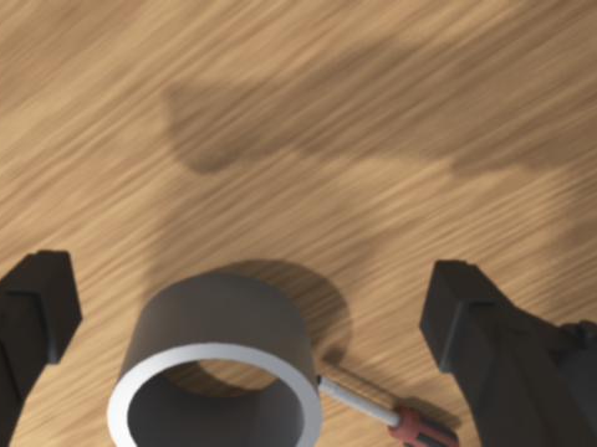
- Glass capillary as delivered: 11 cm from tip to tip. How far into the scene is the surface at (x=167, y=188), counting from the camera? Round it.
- 19 cm
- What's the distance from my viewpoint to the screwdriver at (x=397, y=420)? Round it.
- 25 cm
